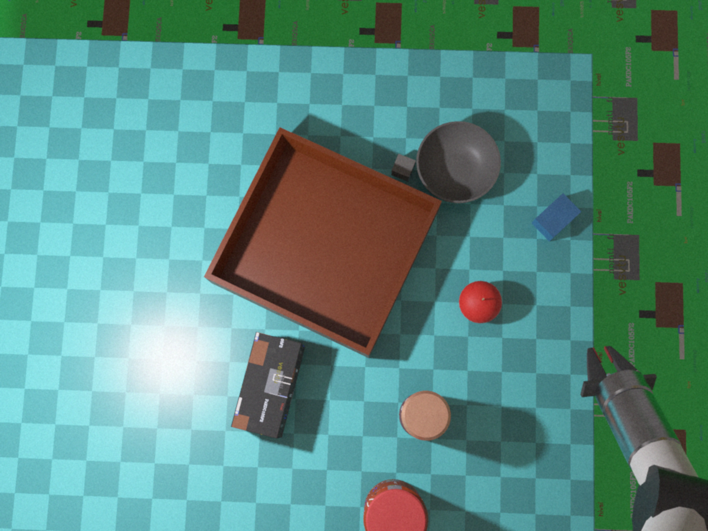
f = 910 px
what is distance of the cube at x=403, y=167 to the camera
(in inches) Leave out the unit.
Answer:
54
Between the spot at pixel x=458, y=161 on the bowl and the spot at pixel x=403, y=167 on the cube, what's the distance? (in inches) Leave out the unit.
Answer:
3.5
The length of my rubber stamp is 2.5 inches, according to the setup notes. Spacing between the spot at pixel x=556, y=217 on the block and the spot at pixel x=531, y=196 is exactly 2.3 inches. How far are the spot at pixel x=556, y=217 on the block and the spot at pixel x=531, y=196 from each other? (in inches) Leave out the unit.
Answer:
2.3
